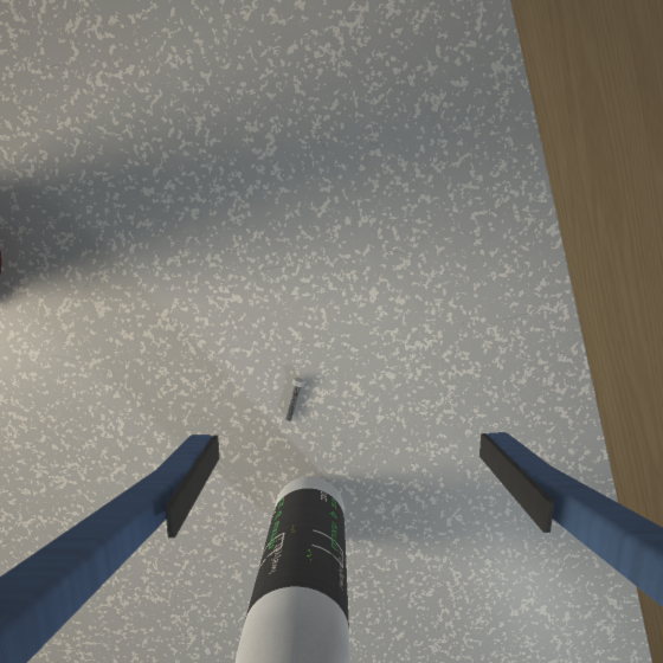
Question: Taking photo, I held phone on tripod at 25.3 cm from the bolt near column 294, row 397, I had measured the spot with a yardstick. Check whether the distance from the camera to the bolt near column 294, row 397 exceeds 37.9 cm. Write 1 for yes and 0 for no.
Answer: 0

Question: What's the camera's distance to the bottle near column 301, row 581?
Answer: 17.6 cm

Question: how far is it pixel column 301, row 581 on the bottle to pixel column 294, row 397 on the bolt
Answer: 11.2 cm

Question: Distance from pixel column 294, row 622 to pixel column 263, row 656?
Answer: 1.7 cm

